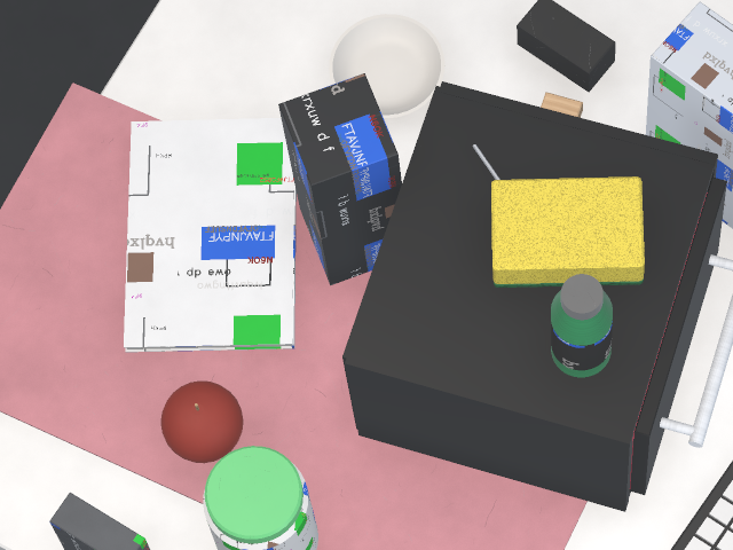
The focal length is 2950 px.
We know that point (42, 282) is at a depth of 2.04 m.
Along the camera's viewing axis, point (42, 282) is 2.04 m out.
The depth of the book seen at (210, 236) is 2.03 m.
